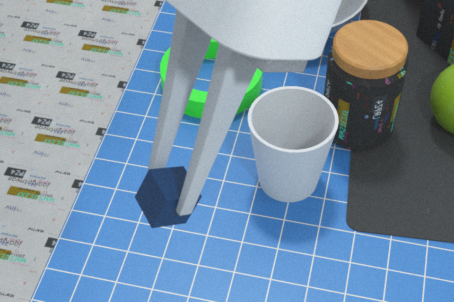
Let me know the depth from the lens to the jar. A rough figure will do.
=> Around 72 cm.
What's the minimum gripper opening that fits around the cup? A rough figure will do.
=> roughly 7 cm
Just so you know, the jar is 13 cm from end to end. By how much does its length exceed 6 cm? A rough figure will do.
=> That would be 7 cm.
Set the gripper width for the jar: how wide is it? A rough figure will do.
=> 7 cm
